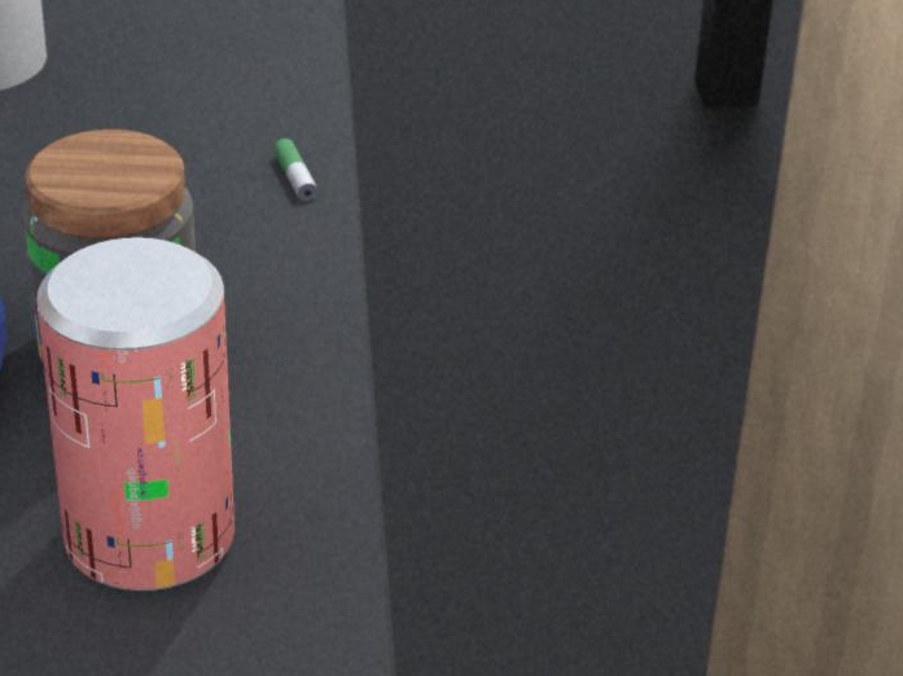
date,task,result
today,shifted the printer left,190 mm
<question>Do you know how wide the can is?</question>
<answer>64 mm</answer>
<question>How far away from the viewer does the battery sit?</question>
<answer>982 mm</answer>
